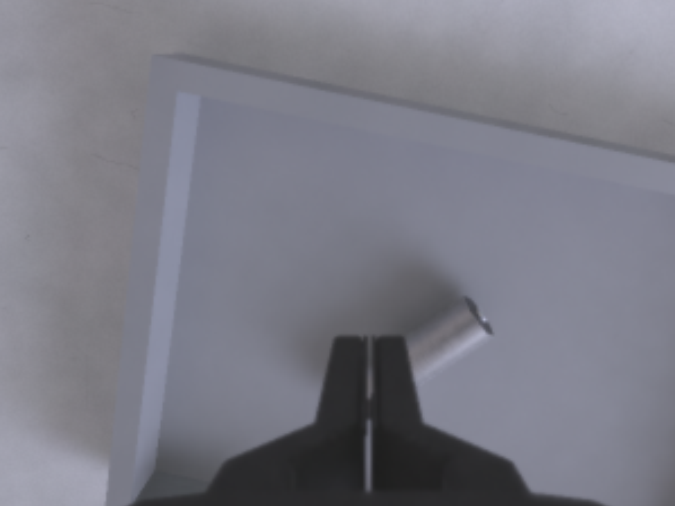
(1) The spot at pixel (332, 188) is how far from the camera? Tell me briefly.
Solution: The spot at pixel (332, 188) sits about 21.7 centimetres away.
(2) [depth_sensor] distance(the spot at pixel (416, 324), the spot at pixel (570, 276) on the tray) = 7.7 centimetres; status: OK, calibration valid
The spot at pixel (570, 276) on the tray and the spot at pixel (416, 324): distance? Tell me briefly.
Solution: Straight line: 7.7 centimetres.
